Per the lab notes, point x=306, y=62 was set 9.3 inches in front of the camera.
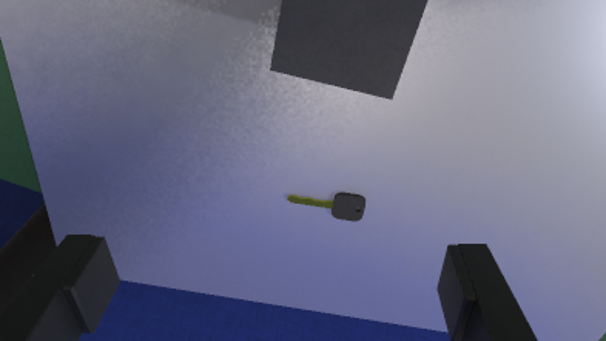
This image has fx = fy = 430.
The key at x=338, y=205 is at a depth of 15 inches.
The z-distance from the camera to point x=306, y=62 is 9.3 inches.
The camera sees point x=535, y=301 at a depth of 17 inches.
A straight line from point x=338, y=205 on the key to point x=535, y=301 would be 9.3 inches long.
